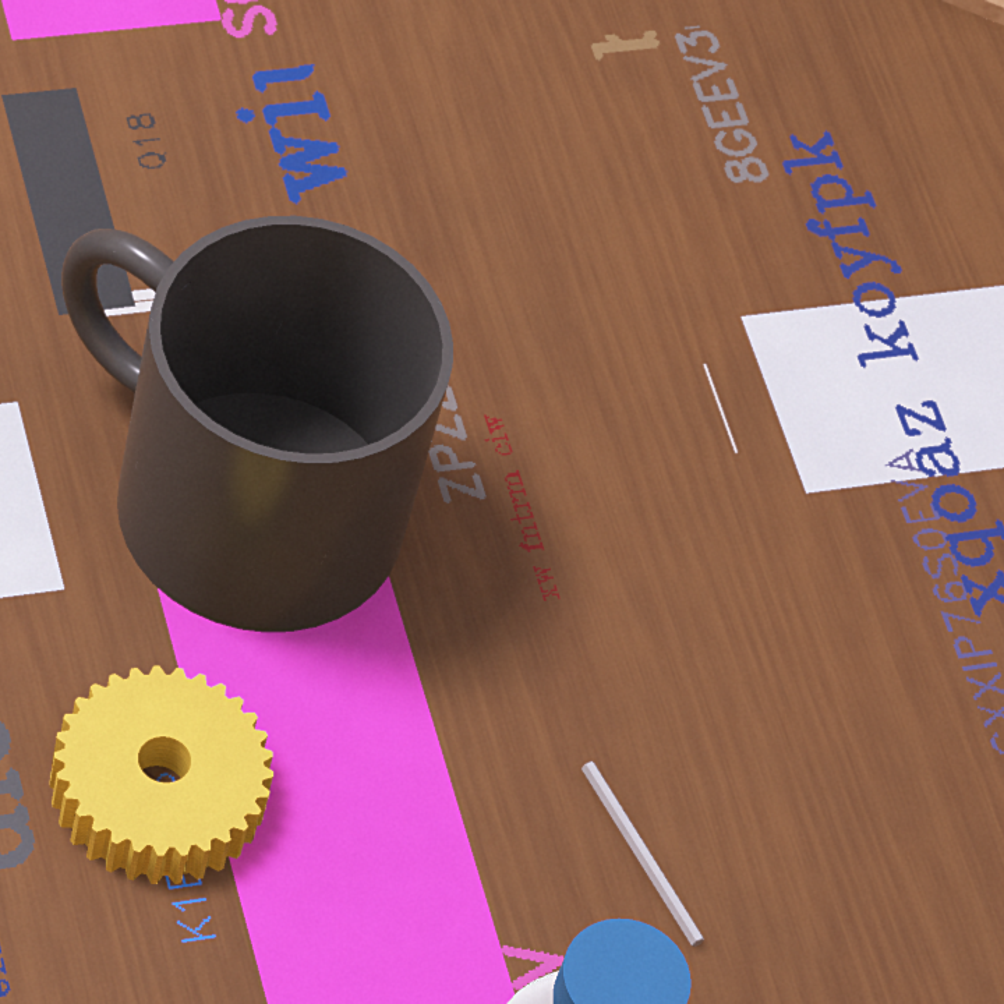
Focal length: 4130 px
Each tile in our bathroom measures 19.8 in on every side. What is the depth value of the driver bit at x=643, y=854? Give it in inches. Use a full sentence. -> Relative to the camera, the driver bit at x=643, y=854 sits at a depth of 44.6 in.
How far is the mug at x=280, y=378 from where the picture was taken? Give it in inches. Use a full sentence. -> Relative to the camera, the mug at x=280, y=378 sits at a depth of 47.1 in.
